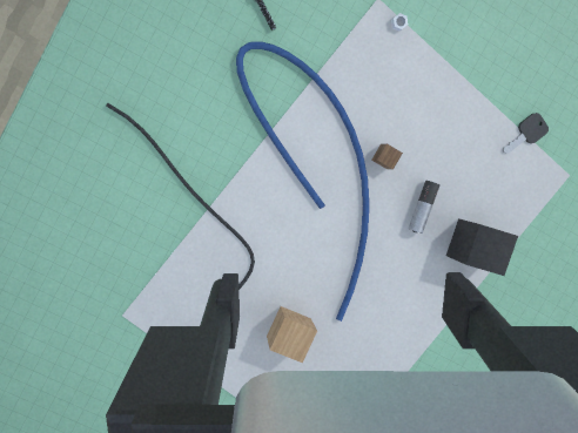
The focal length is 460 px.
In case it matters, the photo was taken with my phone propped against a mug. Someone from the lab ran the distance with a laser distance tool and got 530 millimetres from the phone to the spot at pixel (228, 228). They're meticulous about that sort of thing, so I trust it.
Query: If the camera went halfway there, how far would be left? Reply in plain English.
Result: That would be 265 millimetres.
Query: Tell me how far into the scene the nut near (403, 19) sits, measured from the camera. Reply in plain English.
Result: Measured from the camera, the nut near (403, 19) is 527 millimetres away.
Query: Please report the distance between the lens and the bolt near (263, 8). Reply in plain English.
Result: The depth of the bolt near (263, 8) is 502 millimetres.
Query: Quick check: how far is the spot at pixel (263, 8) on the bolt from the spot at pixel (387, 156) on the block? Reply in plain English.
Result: Taking depth into account, the spot at pixel (263, 8) on the bolt and the spot at pixel (387, 156) on the block are 214 millimetres apart.
